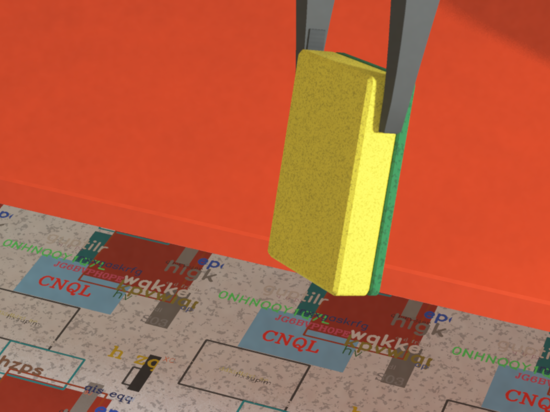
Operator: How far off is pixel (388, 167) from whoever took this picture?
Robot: approx. 85.6 cm
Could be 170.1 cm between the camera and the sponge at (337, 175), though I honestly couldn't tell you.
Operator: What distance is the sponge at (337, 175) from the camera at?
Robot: approx. 86.1 cm
